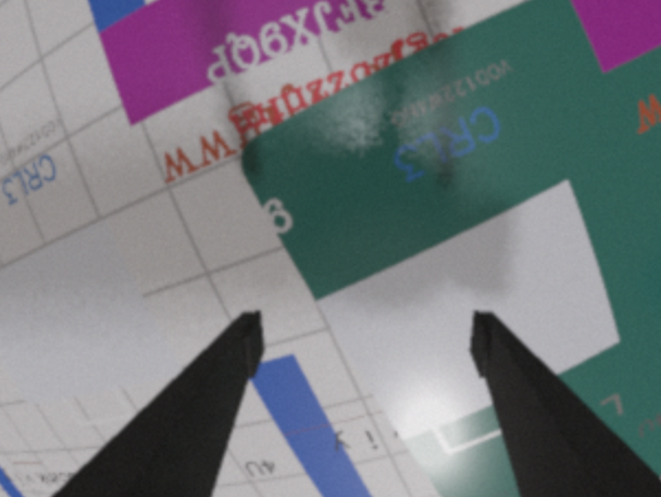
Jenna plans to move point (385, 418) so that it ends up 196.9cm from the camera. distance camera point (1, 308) 21.8cm
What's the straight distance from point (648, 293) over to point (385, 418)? 13.6cm
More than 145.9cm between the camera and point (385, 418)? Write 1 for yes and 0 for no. 0
